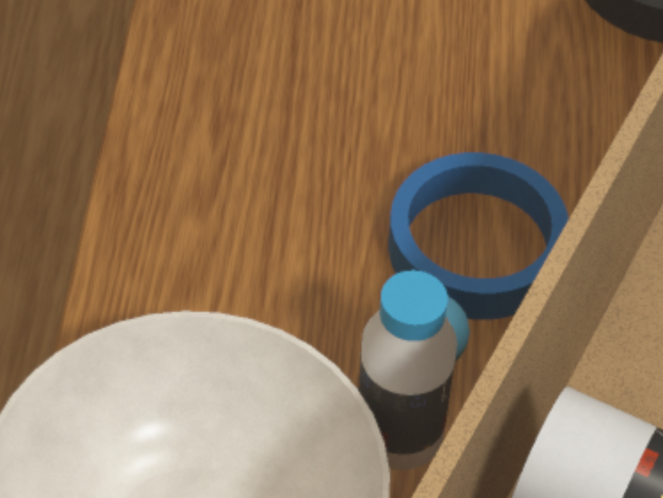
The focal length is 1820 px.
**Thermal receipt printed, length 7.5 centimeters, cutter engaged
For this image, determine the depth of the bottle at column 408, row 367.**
Close to 83 centimeters.

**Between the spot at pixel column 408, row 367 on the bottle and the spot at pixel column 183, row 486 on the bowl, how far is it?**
Close to 13.4 centimeters.

